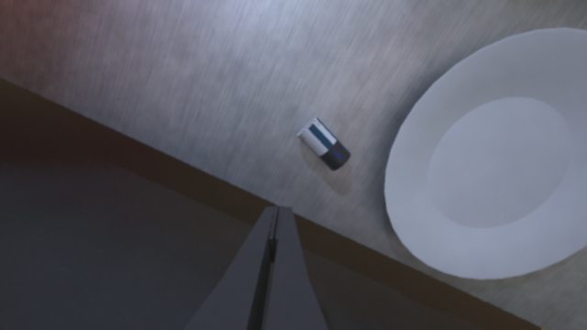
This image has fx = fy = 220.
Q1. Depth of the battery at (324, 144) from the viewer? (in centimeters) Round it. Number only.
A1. 20

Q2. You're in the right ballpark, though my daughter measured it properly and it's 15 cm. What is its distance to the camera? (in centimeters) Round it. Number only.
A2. 15

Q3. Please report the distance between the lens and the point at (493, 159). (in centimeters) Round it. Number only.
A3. 17

